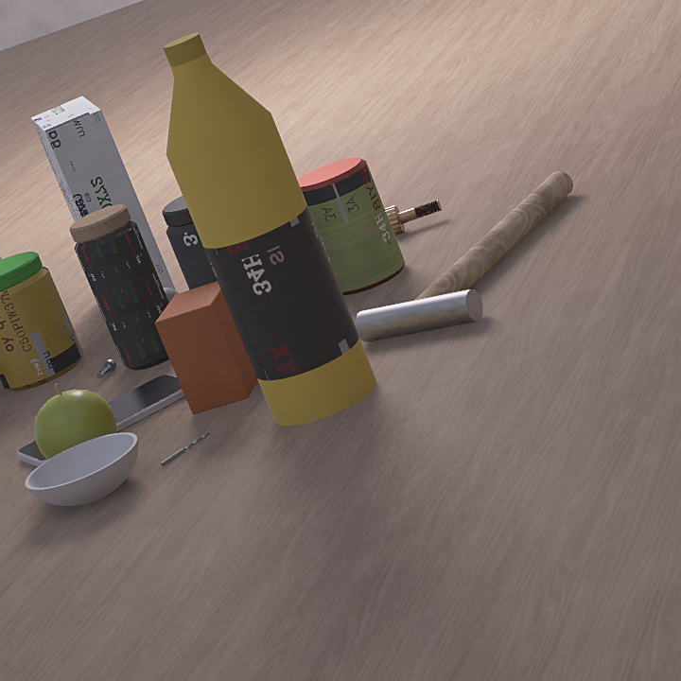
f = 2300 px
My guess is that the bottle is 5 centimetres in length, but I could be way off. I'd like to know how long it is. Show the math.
Depth ≈ 178.0 cm
Endpoints: (180, 38), (330, 414)
Apparent size = √((330 - 180)² + (414 - 38)²) = 405 px
Physical size = depth × apparent size / focal length = 178.0 × 405 / 2300 = 31.3 cm
